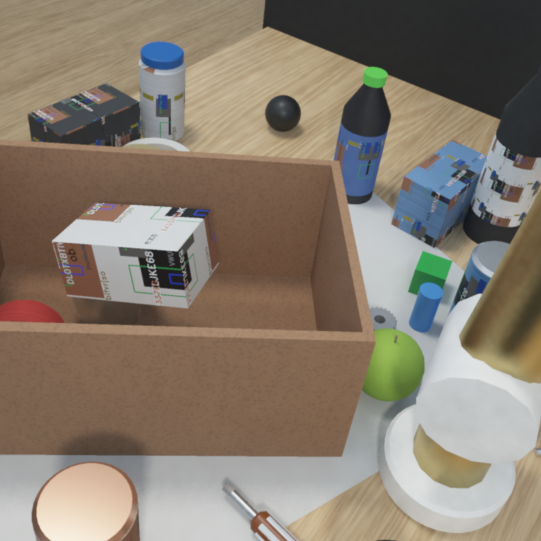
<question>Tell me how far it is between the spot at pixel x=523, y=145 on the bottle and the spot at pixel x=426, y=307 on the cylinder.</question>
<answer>~0.238 m.</answer>
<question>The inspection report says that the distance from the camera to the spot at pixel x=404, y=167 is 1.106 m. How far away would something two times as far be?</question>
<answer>2.212 m.</answer>
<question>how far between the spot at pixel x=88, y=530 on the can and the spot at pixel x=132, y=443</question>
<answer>~0.163 m.</answer>
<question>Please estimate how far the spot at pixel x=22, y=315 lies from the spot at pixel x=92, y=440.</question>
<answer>~0.137 m.</answer>
